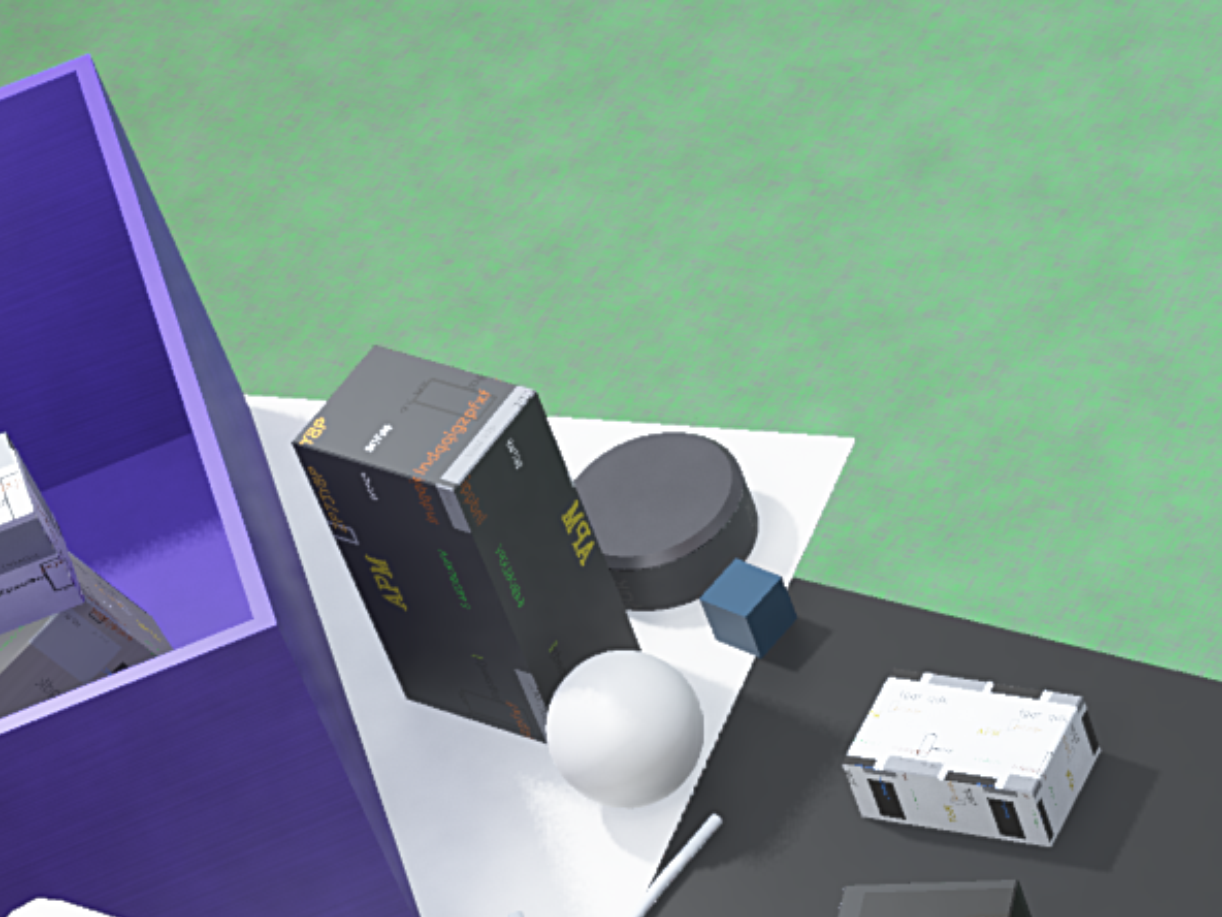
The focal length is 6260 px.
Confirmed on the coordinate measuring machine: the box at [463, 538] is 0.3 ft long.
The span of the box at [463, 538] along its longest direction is 0.3 ft.
